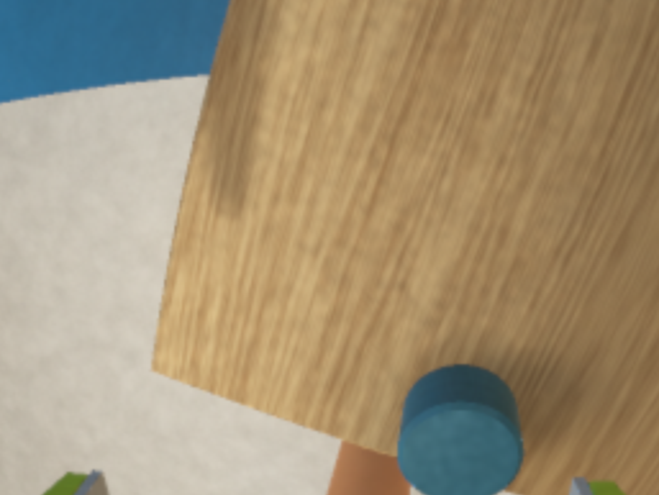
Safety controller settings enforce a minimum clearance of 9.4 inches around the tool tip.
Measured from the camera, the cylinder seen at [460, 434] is 5.6 inches away.
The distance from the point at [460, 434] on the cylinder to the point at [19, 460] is 66.8 inches.
